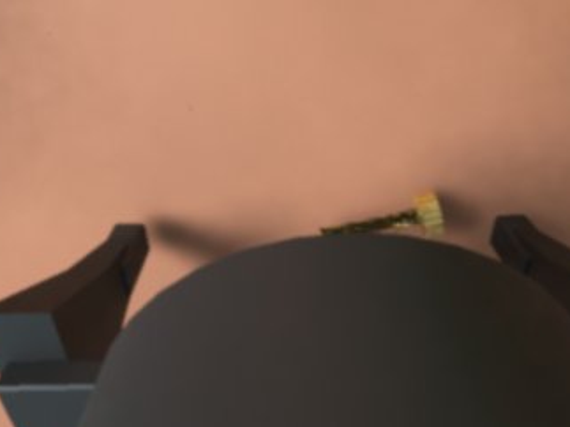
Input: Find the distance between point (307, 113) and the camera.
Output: about 11.6 cm
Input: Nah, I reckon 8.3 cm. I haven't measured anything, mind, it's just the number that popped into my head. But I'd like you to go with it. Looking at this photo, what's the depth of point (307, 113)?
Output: about 11.6 cm
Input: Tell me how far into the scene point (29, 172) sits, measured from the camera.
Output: about 12.6 cm
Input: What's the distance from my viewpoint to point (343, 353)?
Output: about 4.5 cm
